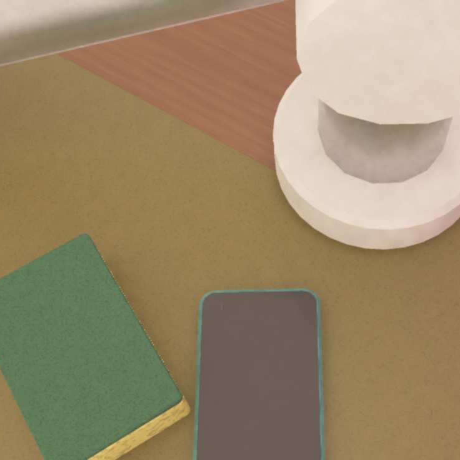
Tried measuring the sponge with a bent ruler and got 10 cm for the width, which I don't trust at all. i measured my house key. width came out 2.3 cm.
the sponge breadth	7 cm.
